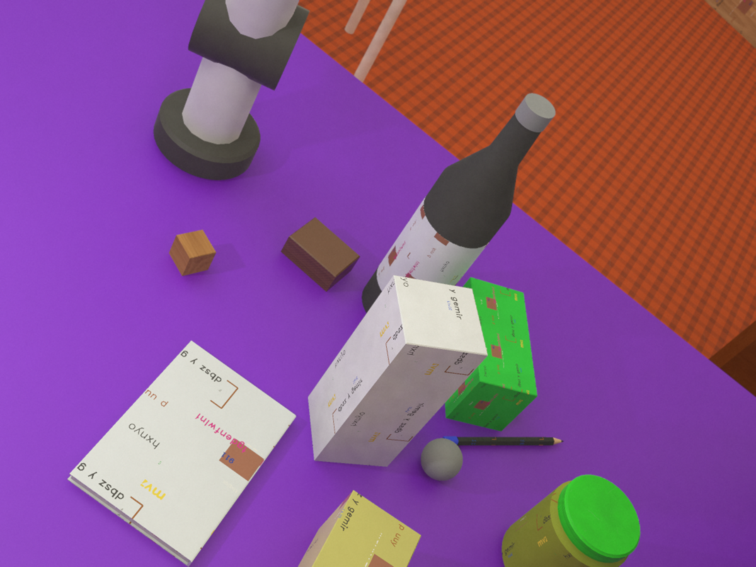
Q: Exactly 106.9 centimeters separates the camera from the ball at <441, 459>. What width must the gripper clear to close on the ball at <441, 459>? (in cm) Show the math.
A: Depth ≈ 106.9 cm (as stated)
Endpoints: (421, 459), (462, 459)
Size in pixels = 462 − 421 = 41 px
Focal length ≈ 950 px
True size = depth × size in pixels / focal length = 106.9 × 41 / 950 = 4.6 cm
